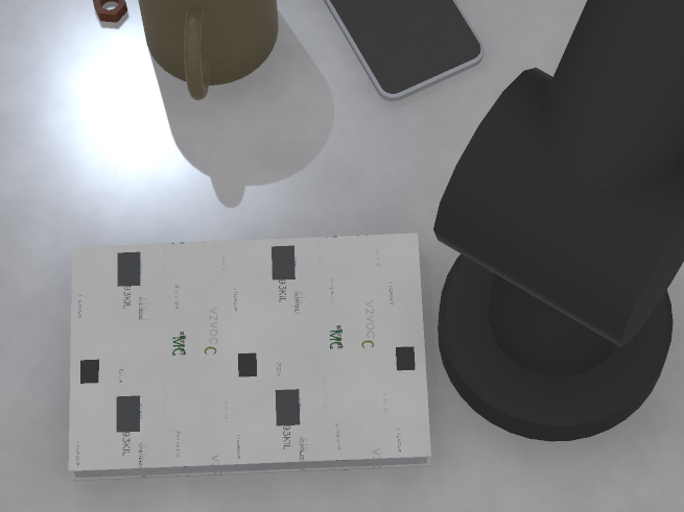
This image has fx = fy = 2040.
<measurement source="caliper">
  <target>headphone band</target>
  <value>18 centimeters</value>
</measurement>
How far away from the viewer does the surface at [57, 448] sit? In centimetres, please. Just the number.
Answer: 121.5
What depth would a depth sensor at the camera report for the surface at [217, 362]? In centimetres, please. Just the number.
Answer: 121.8
